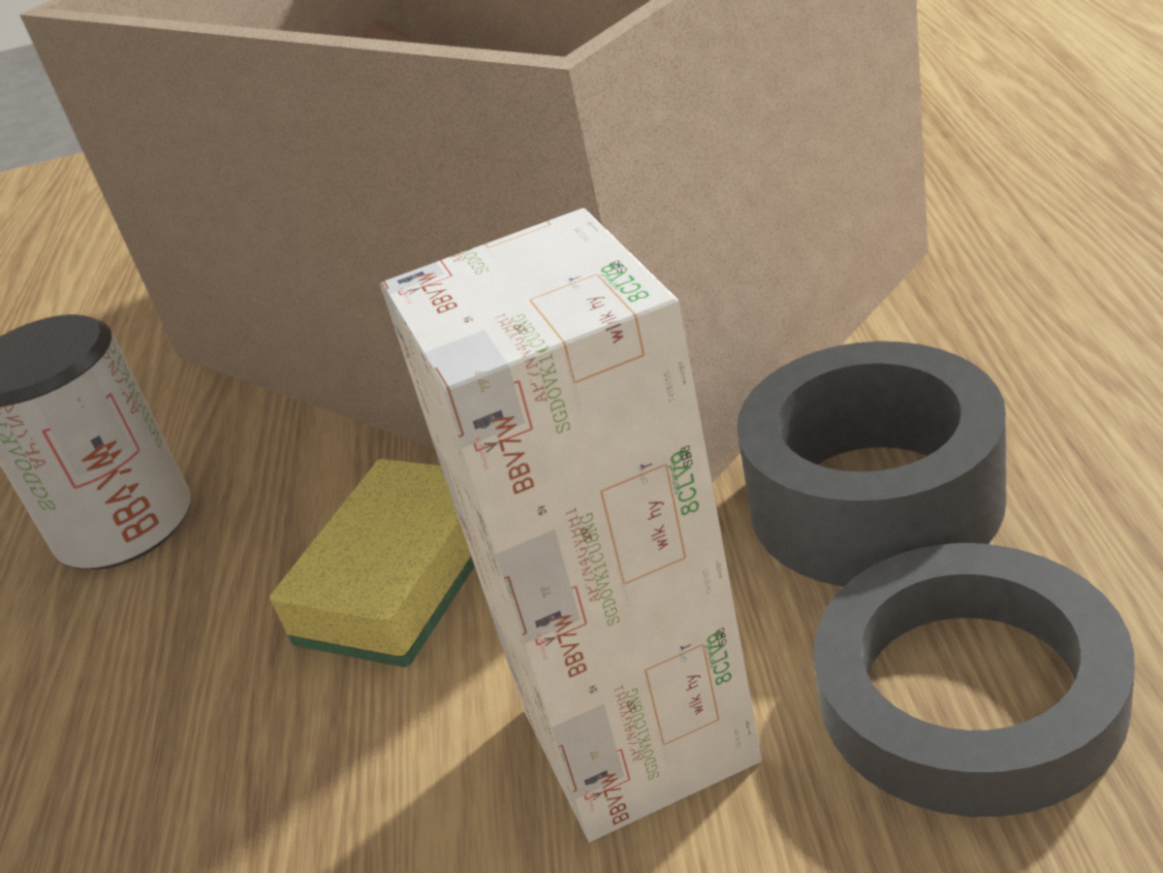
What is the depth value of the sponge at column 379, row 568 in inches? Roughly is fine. approximately 22 inches
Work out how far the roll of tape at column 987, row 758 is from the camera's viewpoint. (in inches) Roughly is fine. approximately 17 inches
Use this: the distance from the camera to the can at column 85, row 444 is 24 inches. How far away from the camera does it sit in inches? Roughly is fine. 24 inches
